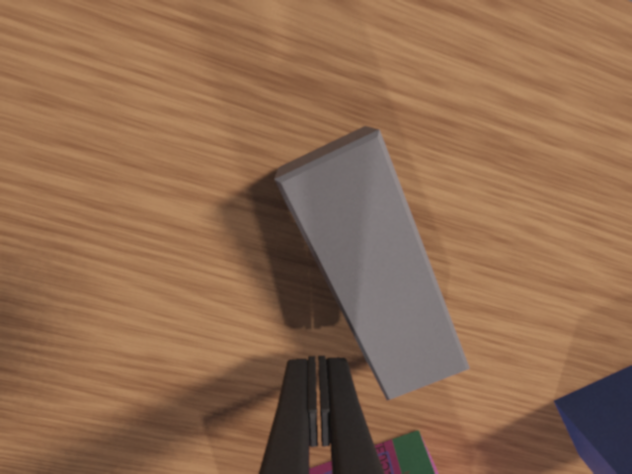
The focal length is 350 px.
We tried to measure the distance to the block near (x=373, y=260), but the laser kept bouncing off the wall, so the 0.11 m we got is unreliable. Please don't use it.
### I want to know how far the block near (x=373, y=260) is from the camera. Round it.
0.08 m

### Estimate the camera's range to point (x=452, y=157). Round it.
0.09 m

